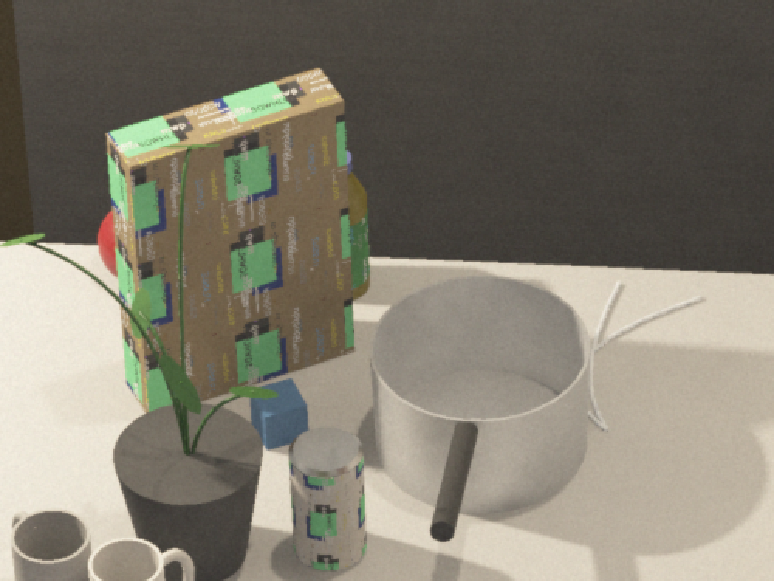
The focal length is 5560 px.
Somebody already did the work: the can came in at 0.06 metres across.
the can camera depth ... 4.57 metres
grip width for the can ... 0.06 metres
